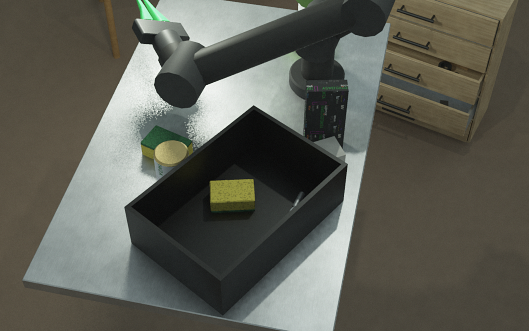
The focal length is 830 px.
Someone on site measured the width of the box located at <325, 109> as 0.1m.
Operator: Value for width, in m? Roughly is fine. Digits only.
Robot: 0.1
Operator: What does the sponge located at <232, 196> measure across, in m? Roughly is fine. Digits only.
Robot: 0.1
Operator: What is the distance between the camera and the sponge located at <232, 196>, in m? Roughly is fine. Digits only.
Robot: 1.9
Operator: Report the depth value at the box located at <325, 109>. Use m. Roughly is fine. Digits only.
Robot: 2
